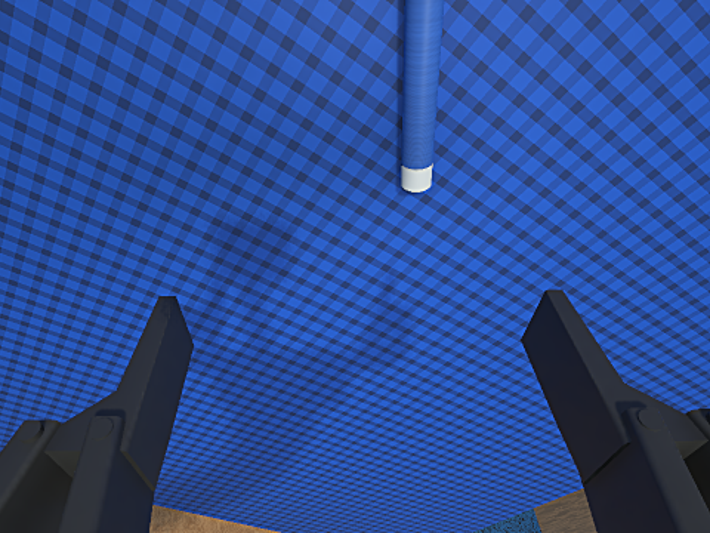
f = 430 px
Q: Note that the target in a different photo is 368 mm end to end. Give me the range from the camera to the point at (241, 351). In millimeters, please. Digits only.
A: 346
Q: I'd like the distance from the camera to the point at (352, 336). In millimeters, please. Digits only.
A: 341
